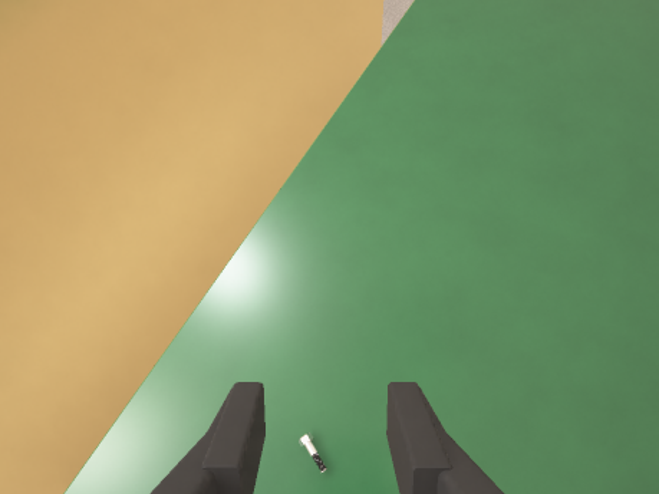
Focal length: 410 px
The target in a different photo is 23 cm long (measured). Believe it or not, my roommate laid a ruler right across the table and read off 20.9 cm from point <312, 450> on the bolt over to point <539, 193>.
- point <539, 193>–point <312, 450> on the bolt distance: 20.9 cm
